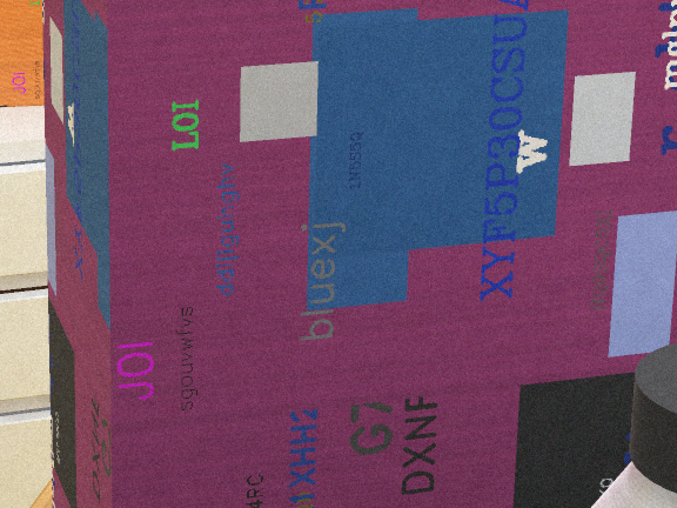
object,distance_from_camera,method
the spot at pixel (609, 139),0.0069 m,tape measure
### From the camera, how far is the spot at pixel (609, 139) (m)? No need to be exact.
That 0.0069 m doesn't fit this picture. I'd estimate 0.47 m.

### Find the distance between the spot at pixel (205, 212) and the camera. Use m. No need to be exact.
About 0.45 m

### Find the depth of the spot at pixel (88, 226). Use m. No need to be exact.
About 0.46 m

